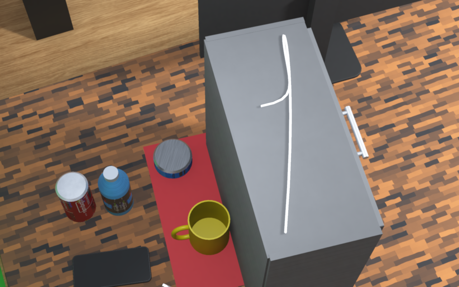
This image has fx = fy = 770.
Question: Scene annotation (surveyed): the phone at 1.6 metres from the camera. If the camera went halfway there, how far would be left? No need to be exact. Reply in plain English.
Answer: That would be 0.8 metres.

